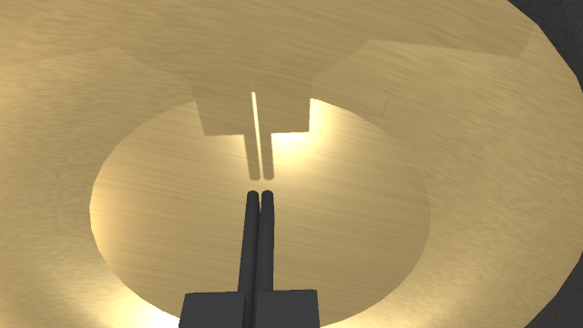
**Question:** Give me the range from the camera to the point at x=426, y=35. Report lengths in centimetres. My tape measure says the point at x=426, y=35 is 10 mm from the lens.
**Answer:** 10 mm can't be right. It looks like about 10.4 centimeters.

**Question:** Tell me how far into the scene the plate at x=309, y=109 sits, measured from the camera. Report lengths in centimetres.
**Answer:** About 12.9 centimeters.

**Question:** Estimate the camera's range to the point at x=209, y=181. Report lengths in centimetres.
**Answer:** About 14.5 centimeters.

